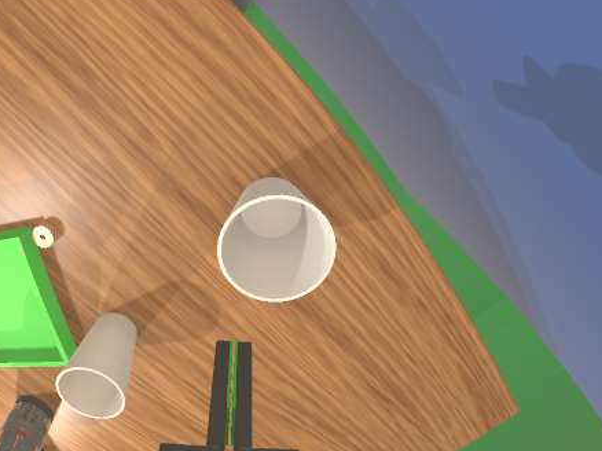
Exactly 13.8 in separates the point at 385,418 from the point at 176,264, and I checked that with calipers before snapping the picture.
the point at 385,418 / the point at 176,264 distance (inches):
13.8
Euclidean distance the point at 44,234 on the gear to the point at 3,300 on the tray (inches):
4.8
